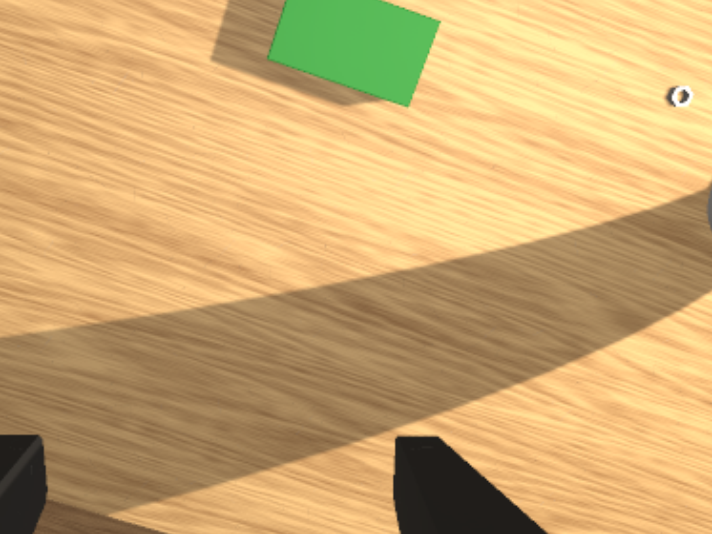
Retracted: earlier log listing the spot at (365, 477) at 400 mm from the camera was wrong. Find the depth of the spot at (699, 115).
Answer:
486 mm
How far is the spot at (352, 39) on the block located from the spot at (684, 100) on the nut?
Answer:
243 mm
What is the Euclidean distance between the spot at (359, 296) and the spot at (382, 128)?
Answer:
122 mm
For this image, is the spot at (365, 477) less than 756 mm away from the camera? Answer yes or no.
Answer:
yes
